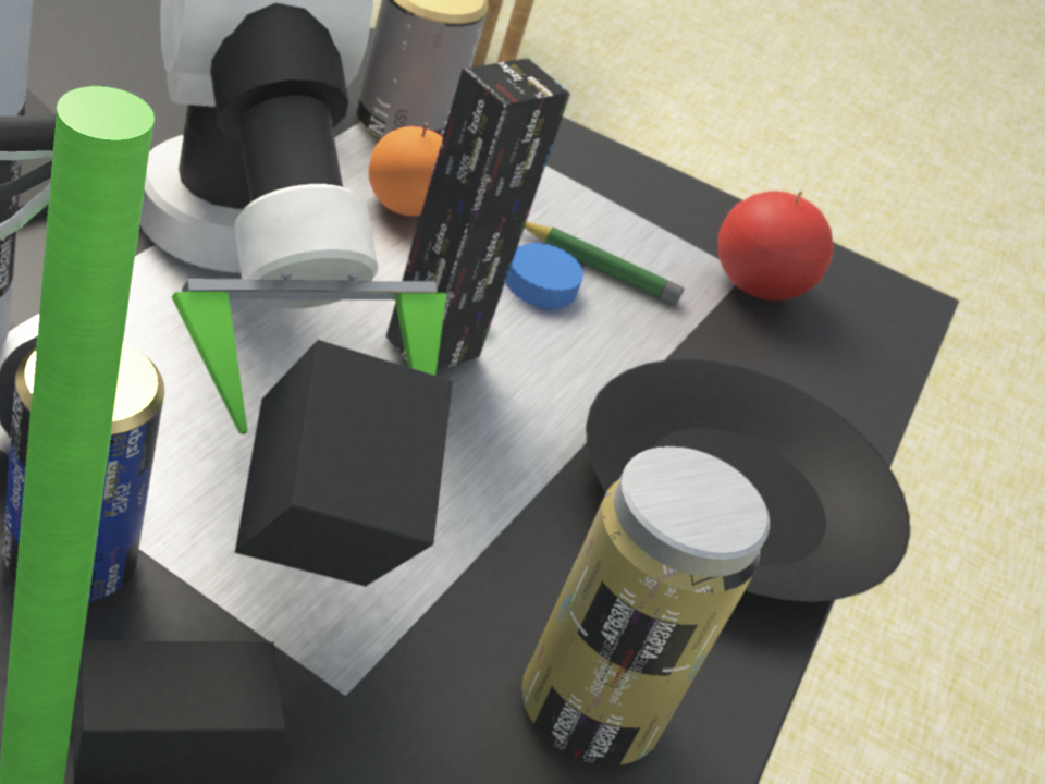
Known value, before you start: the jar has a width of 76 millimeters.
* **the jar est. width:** 76 millimeters
